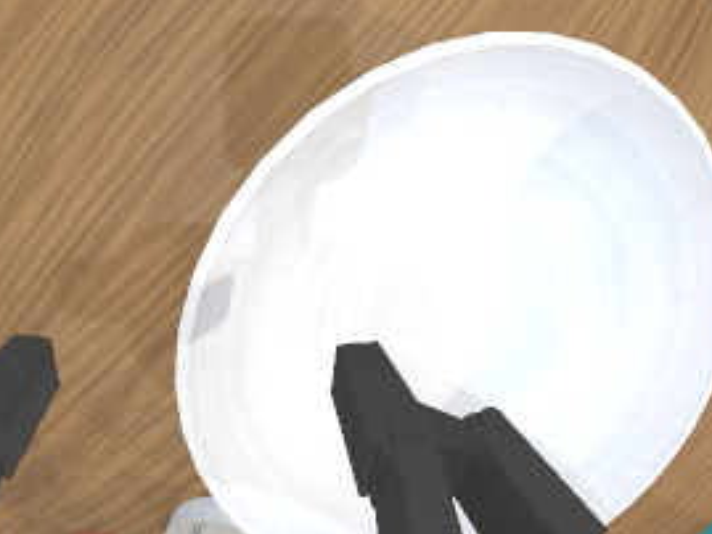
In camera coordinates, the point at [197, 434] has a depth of 11.7 centimetres.
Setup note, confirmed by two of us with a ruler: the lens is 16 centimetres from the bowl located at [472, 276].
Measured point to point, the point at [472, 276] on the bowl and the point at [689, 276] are 8.4 centimetres apart.
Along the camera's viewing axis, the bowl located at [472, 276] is 16 centimetres out.
